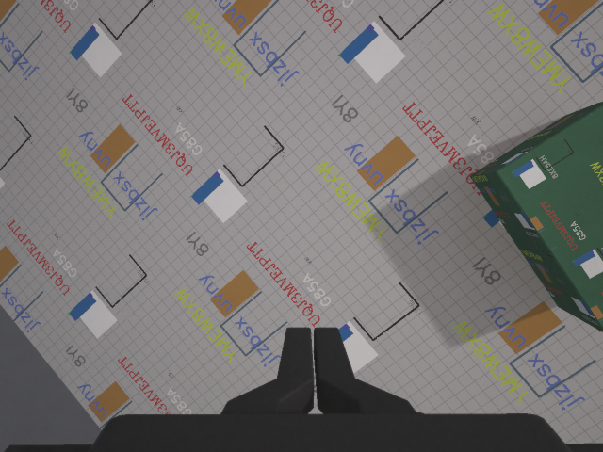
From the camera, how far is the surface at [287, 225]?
29.3 cm
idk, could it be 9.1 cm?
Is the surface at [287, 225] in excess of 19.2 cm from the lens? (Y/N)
Y
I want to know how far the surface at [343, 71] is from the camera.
27.5 cm
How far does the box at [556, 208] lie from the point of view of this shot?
21.2 cm
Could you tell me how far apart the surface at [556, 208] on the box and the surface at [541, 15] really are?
14.2 cm
